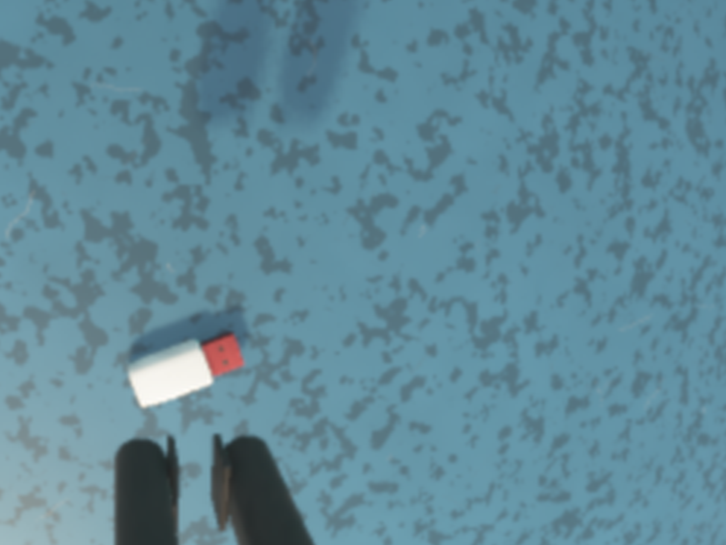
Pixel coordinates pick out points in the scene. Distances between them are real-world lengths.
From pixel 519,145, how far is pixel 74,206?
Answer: 0.165m
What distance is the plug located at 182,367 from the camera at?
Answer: 0.211m
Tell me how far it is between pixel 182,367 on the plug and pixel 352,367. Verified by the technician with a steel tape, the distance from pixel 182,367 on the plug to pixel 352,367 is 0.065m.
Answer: 0.065m
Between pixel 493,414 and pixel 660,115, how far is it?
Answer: 0.147m
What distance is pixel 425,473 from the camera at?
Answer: 0.274m
